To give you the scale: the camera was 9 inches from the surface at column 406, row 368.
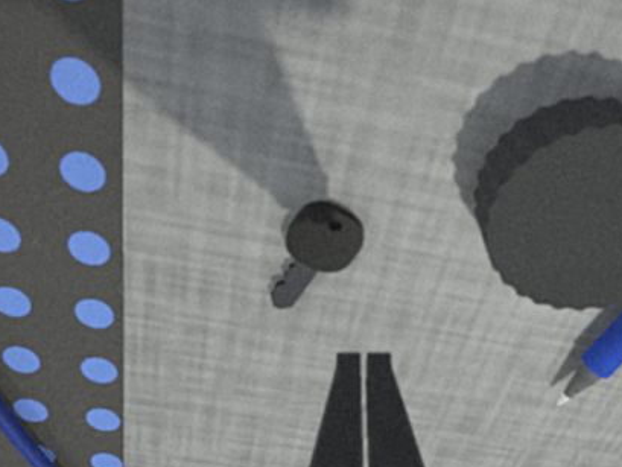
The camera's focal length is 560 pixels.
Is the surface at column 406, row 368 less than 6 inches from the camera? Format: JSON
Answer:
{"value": false}
